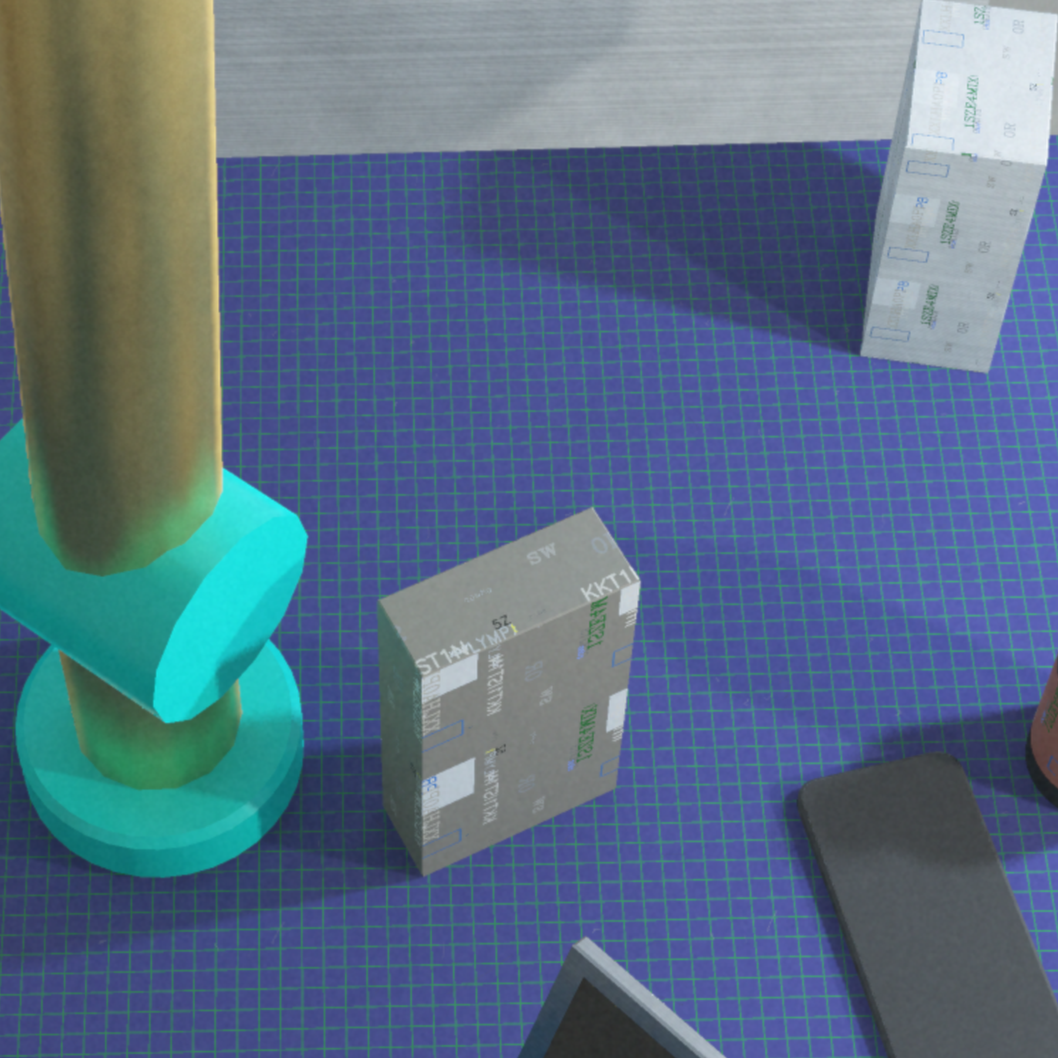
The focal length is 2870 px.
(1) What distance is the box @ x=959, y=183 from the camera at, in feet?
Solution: 4.2
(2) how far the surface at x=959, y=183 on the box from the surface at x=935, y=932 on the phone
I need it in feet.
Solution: 1.1
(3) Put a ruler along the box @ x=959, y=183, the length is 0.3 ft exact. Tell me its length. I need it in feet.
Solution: 0.3
